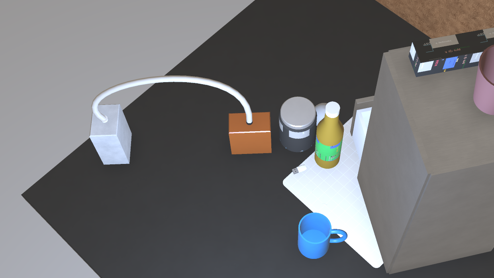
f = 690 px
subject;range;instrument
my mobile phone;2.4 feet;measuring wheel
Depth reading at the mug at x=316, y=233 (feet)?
around 5.1 feet

